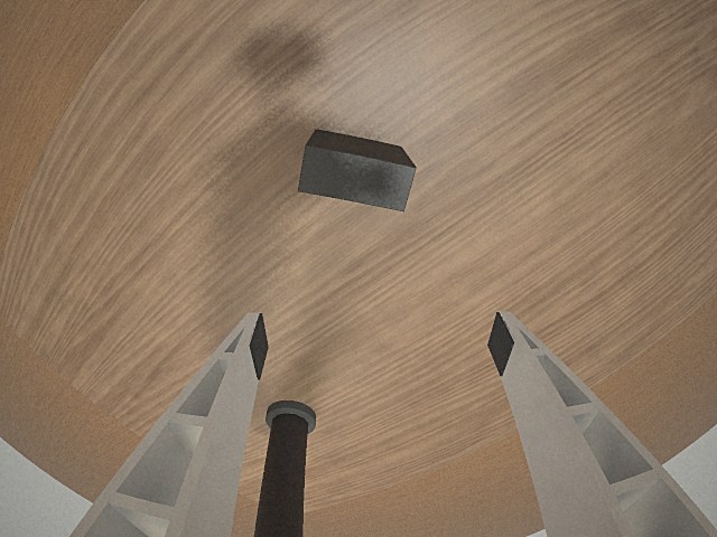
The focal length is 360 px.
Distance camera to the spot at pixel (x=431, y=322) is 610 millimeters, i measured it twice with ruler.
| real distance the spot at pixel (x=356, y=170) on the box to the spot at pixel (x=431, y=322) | 342 millimeters. |
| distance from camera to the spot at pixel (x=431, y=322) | 610 millimeters. |
